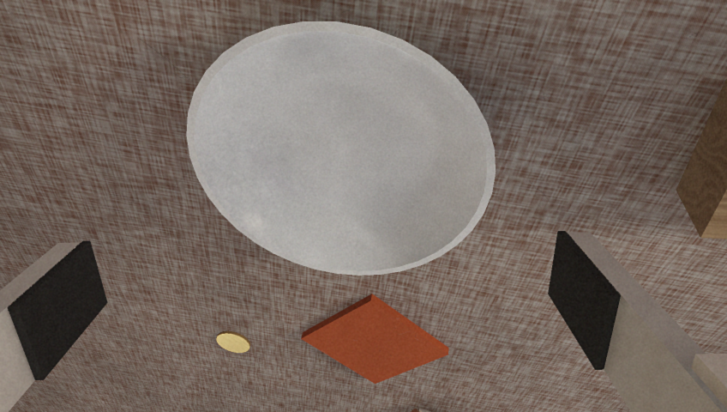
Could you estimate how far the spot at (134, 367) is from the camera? about 38 cm
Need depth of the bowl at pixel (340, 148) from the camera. about 20 cm
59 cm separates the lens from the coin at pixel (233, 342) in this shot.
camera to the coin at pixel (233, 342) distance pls 59 cm
